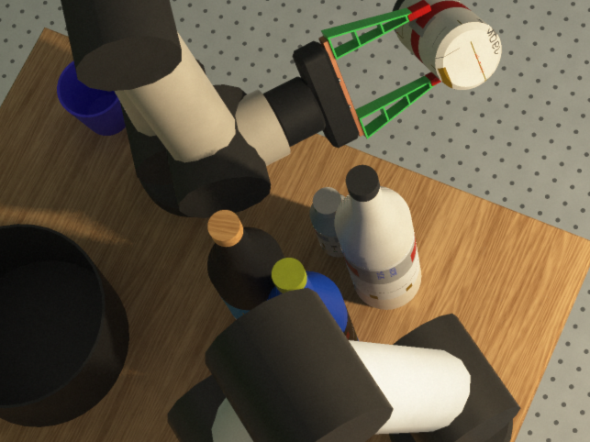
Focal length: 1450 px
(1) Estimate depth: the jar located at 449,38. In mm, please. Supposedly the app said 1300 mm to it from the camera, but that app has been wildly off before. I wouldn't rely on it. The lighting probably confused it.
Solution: 1450 mm
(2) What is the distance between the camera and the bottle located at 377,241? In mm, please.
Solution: 1395 mm
